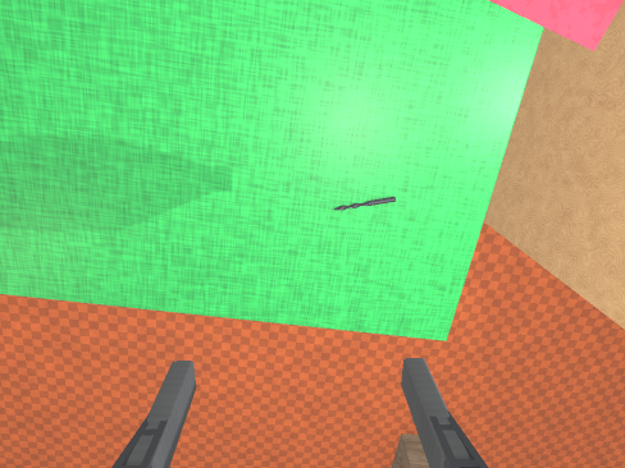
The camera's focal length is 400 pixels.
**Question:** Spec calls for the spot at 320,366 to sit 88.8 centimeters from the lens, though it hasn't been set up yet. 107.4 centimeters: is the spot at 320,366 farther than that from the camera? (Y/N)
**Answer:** Y.

